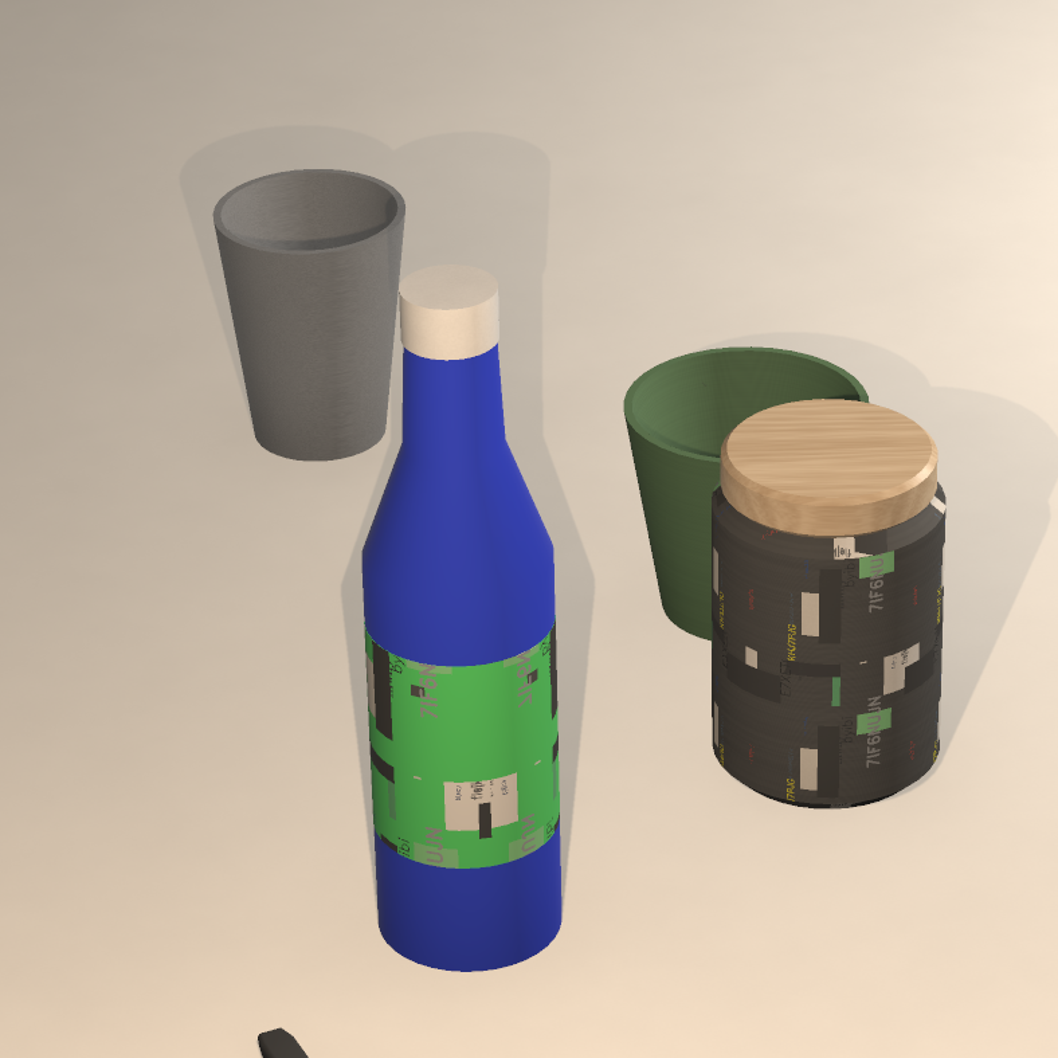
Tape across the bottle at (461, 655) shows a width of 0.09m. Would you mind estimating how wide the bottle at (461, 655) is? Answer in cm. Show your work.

Actual span ≈ 9.0 cm, as given
There's nothing to calculate: the width is 9.0 cm.
